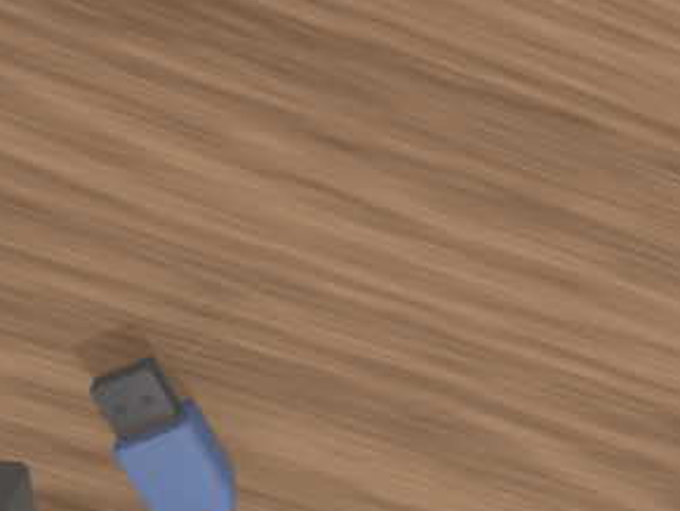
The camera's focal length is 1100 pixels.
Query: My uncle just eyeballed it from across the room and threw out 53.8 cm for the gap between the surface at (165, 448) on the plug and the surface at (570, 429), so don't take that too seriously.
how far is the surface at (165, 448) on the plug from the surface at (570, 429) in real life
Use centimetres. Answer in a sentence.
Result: Measured in 3D, the distance from the surface at (165, 448) on the plug to the surface at (570, 429) is 7.6 cm.
